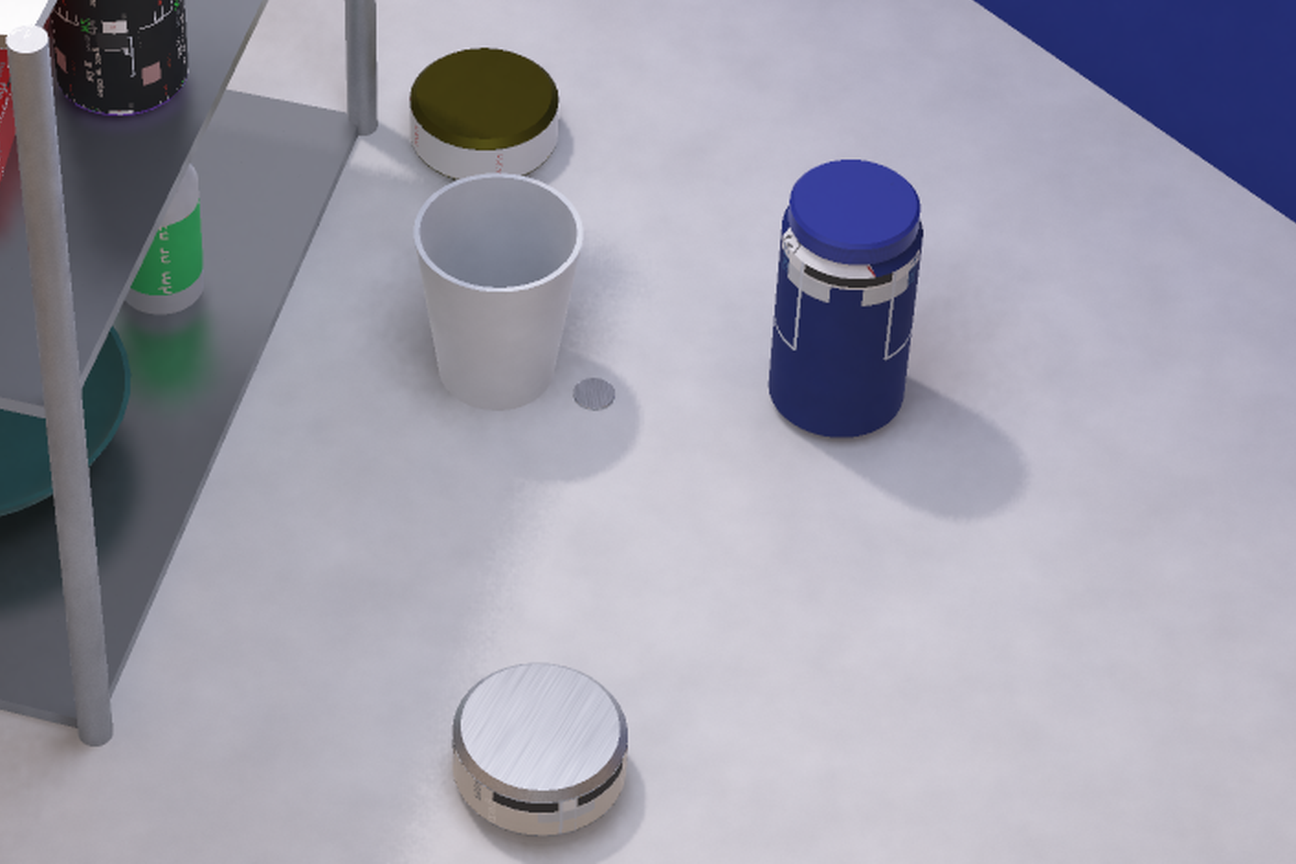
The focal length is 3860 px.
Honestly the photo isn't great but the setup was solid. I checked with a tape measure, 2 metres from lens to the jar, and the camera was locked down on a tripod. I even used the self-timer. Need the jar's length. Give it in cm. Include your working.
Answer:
Distance = 200.0 cm (your figure)
Edges: (829, 435), (860, 159)
Apparent size = √((860 − 829)² + (435 − 159)²) = 278 px
Physical size = distance × apparent size ÷ focal length = 200.0 × 278 ÷ 3860 = 14.4 cm
